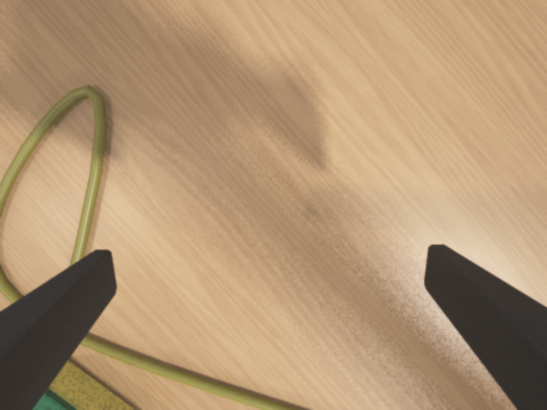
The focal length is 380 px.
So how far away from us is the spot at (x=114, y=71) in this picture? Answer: 0.212 m
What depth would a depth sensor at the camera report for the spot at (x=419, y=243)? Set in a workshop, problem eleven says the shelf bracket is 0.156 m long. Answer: 0.206 m
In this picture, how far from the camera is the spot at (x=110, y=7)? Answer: 0.208 m
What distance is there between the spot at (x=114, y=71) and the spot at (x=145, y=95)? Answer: 0.022 m
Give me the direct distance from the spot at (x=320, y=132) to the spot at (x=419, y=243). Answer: 0.081 m
